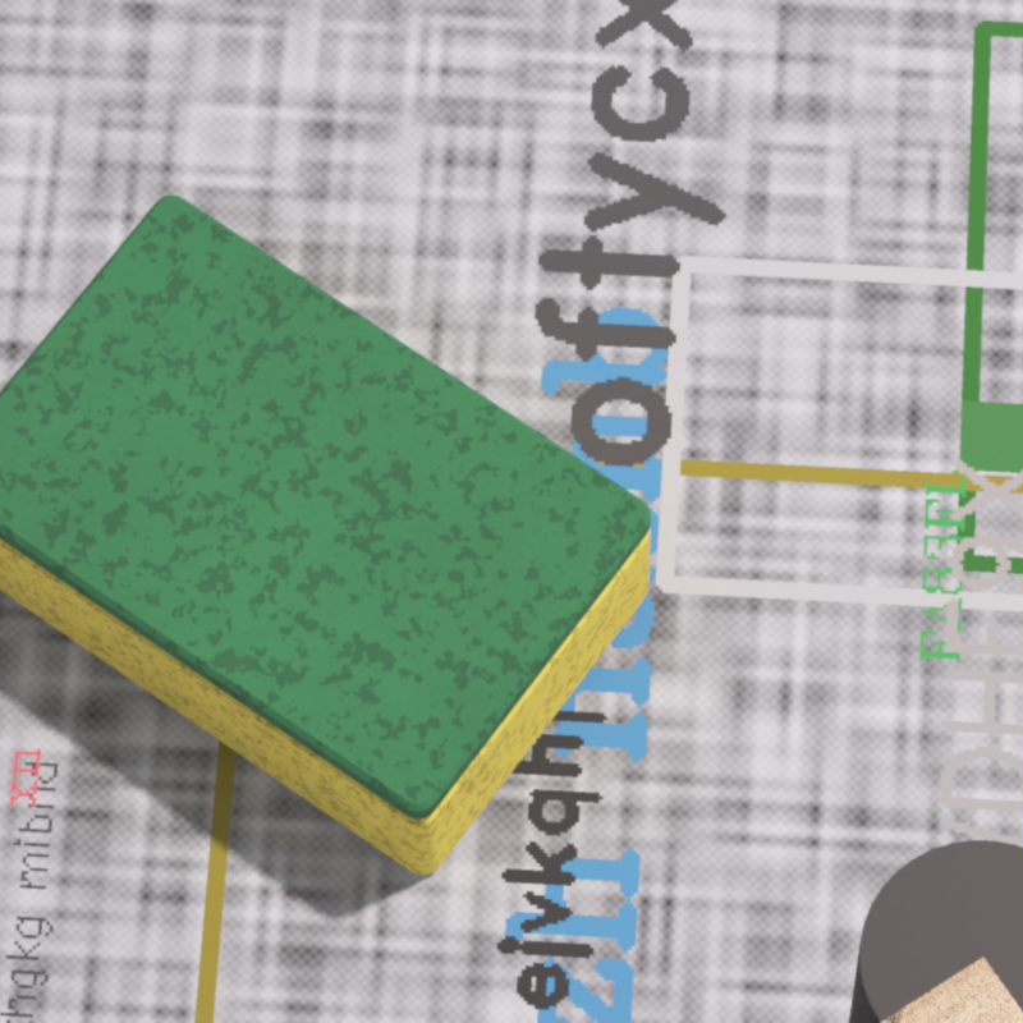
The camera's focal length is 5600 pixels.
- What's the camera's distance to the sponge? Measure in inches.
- 38.1 inches
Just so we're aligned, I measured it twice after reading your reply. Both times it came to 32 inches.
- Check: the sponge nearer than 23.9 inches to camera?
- nope
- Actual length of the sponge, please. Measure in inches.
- 3.7 inches
